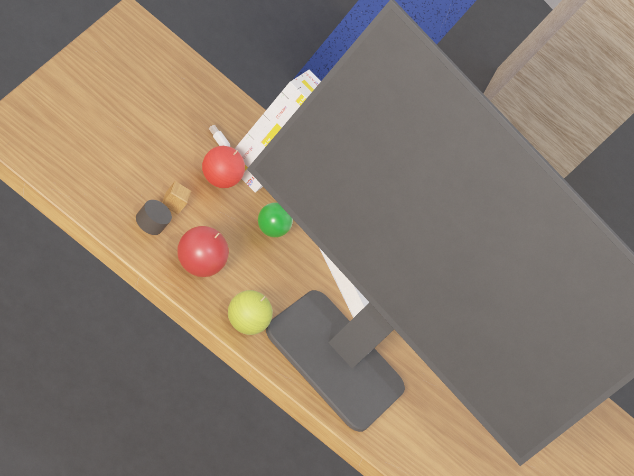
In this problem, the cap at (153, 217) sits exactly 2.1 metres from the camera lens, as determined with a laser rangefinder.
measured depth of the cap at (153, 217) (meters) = 2.1
